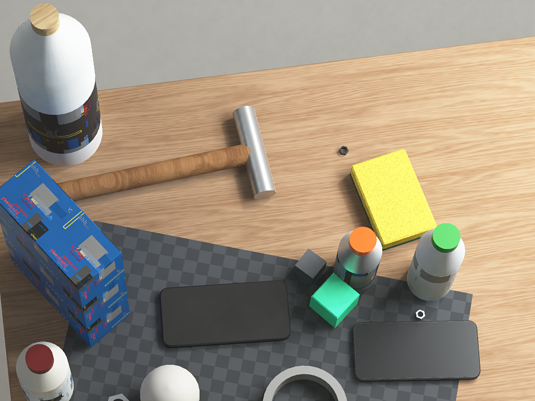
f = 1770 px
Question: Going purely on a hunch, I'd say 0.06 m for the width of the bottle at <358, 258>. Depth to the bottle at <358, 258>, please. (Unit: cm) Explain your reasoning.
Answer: Physical size ≈ 4.8 cm
Edge pixels: (337, 252), (378, 264)
Size in pixels = √((378 − 337)² + (264 − 252)²) = 43 px
Distance = focal length × physical size / size in pixels = 1770 × 4.8 / 43 = 197.6 cm
